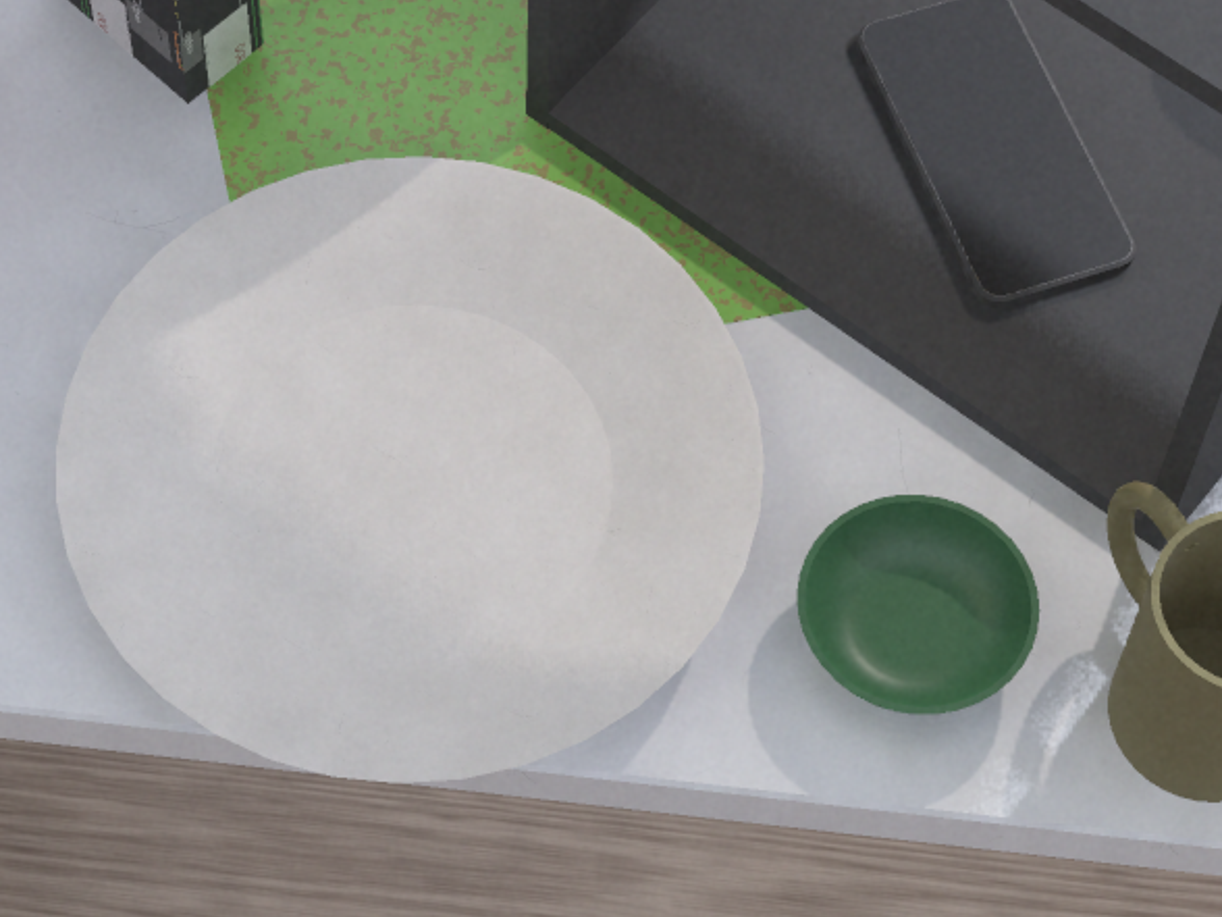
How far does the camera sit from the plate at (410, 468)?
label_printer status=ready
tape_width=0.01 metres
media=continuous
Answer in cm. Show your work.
Real size ≈ 26.6 cm
Endpoints: (60, 434), (759, 504)
Size in the image = √((759 - 60)² + (504 - 434)²) = 702 px
Focal length ≈ 3430 px
Depth = focal length × real size / size in the image = 3430 × 26.6 / 702 = 130.0 cm
